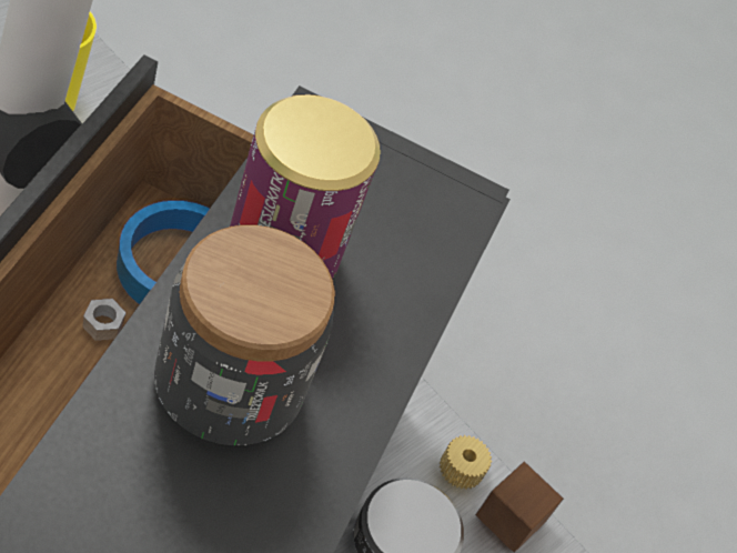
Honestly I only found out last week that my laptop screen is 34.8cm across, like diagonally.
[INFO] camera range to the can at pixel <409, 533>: 103.3cm
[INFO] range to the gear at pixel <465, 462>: 110cm
